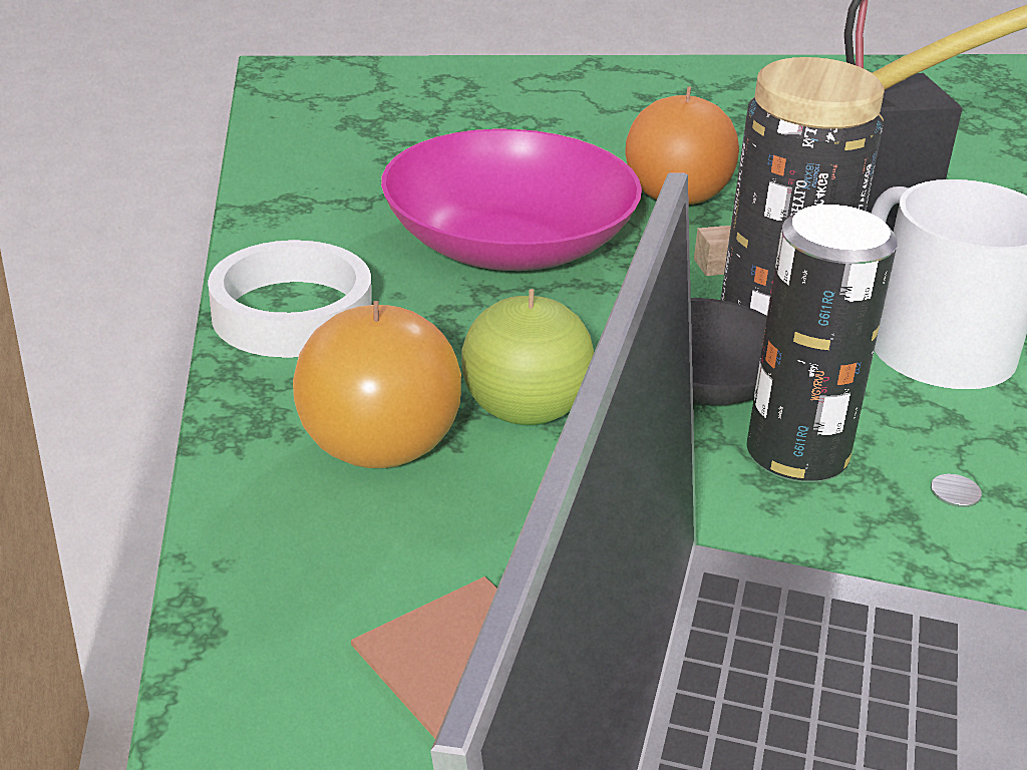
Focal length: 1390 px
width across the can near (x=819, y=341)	0.052 meters
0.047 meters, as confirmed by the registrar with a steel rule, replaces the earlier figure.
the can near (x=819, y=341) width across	0.047 meters
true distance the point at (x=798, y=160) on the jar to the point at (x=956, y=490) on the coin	0.171 meters
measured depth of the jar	0.664 meters
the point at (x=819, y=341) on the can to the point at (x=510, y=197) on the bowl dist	0.306 meters
